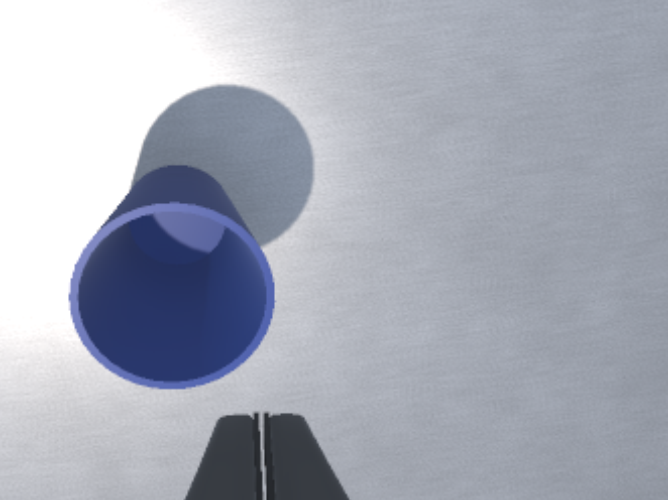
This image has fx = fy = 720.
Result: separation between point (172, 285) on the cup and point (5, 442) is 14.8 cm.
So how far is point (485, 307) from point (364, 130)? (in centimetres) Roughly 12.9 centimeters.
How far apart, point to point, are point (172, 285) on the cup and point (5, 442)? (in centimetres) 14.8 centimeters.
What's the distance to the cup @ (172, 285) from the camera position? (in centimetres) Roughly 36.3 centimeters.
